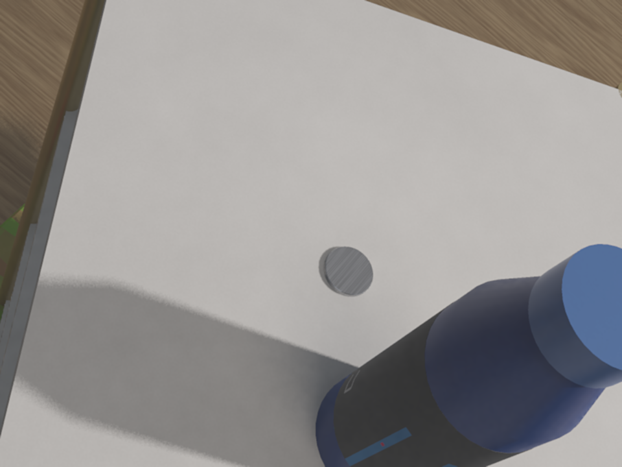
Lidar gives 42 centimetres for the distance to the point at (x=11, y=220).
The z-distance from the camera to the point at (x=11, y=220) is 42 centimetres.
